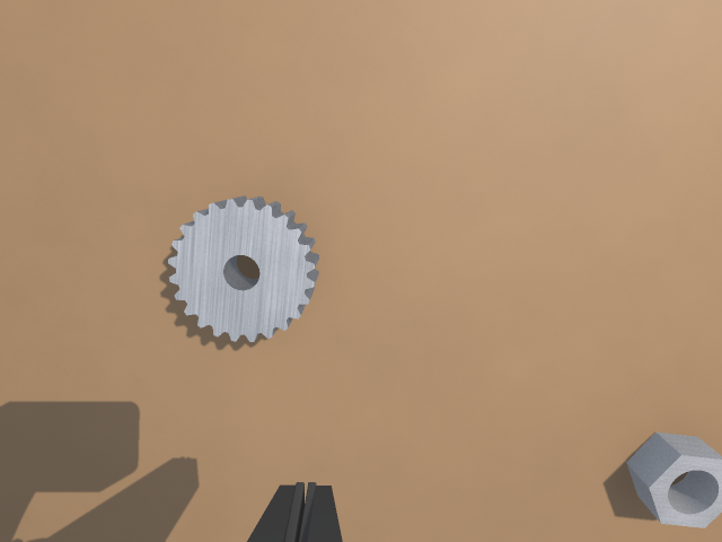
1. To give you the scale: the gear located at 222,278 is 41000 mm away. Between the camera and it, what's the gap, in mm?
Roughly 170 mm. The 41000 mm figure must have the wrong number or unit.
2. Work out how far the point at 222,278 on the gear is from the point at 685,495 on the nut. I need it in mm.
Approximately 215 mm
